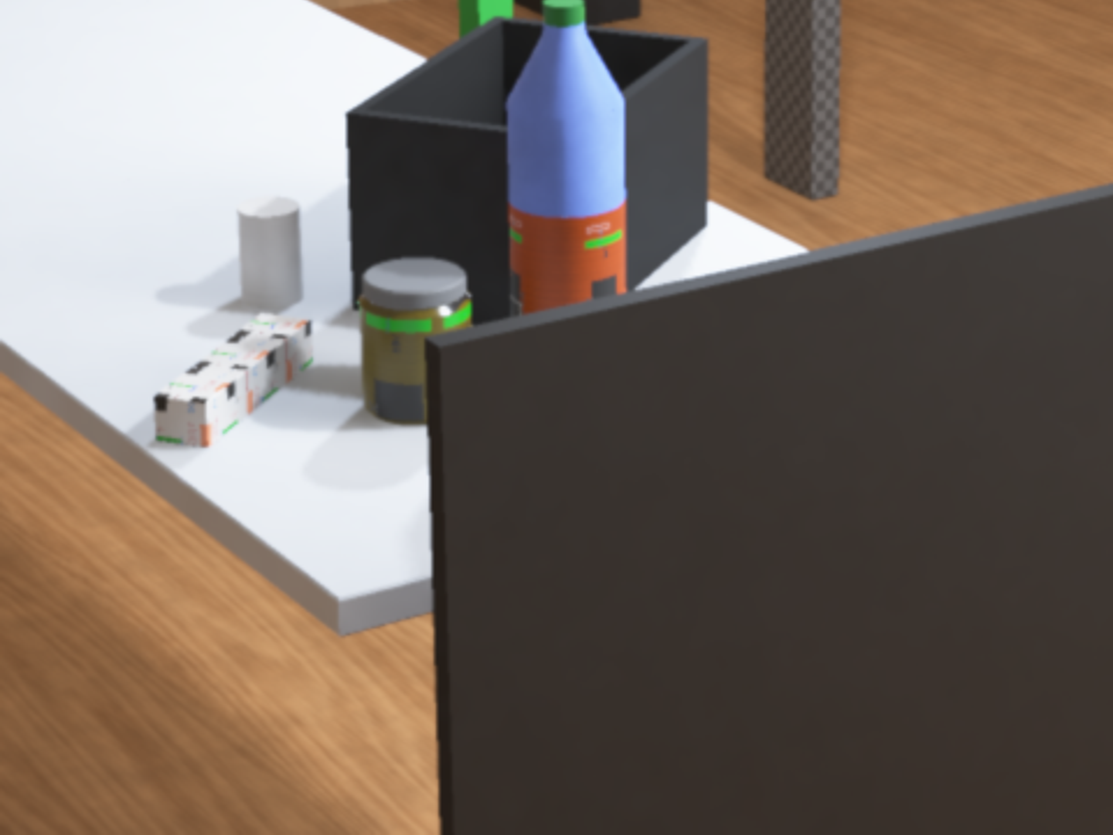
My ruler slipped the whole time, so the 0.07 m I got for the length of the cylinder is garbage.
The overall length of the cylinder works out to 0.09 m.
